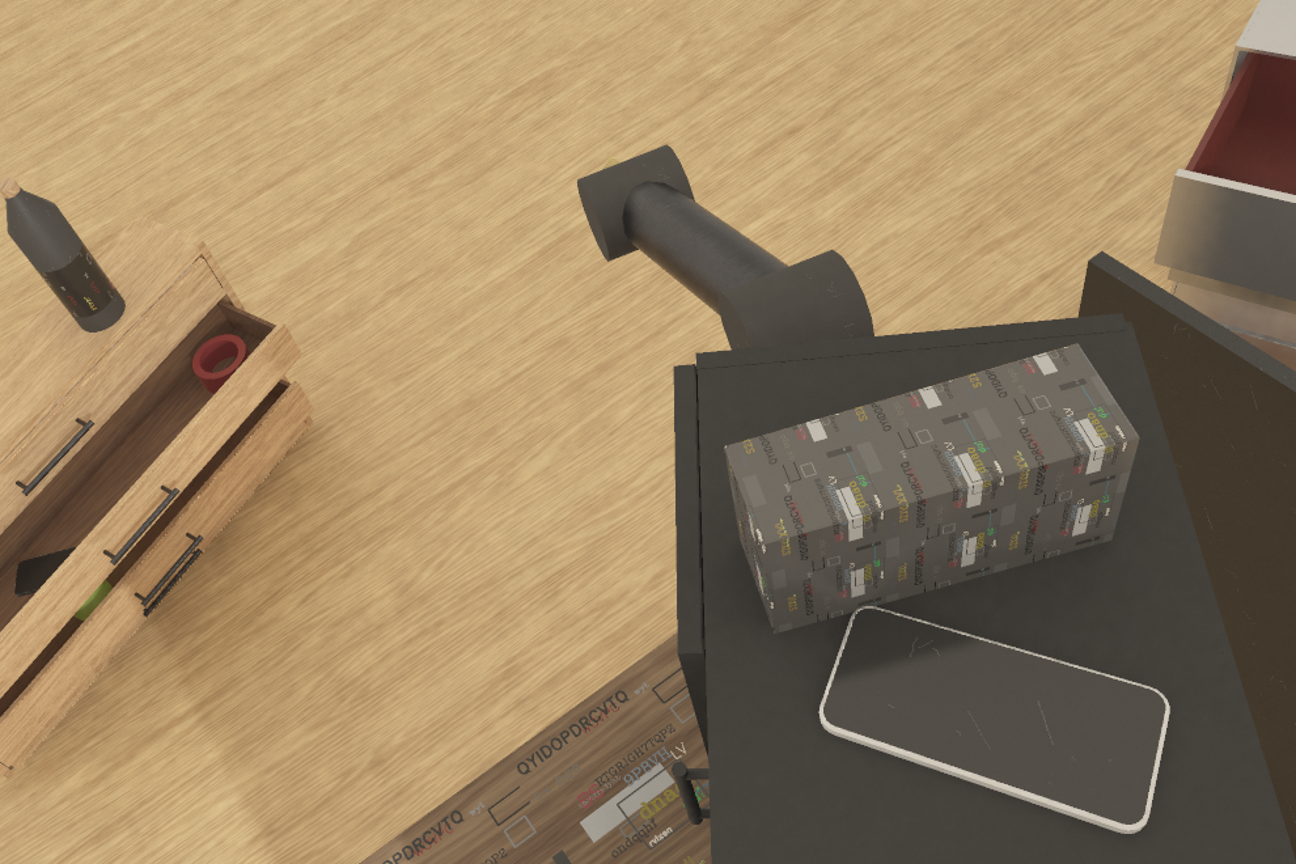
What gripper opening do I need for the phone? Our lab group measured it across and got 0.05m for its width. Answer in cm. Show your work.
True size = 5.0 cm (your figure)
So the width is 5.0 cm.
